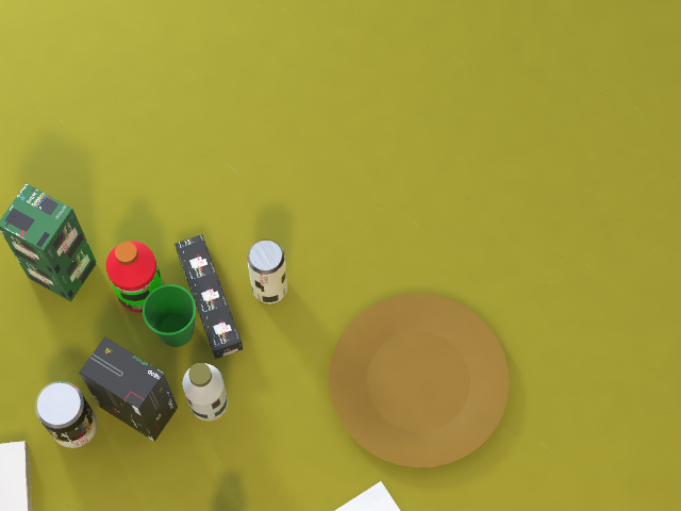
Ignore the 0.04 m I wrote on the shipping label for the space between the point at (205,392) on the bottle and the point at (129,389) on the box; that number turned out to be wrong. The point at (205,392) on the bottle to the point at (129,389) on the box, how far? That's roughly 0.11 m.
